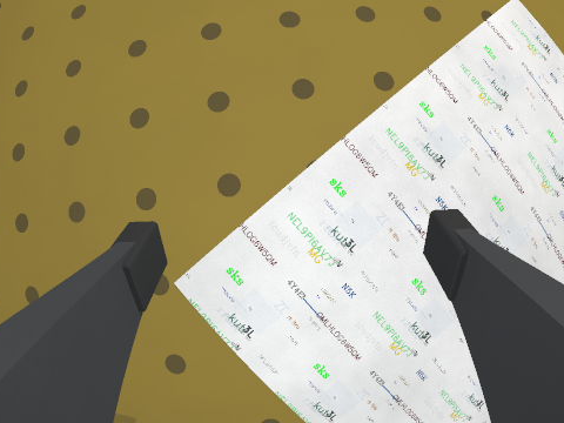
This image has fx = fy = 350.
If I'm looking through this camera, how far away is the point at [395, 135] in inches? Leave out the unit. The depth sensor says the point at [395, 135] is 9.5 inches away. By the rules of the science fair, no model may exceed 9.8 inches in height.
9.5
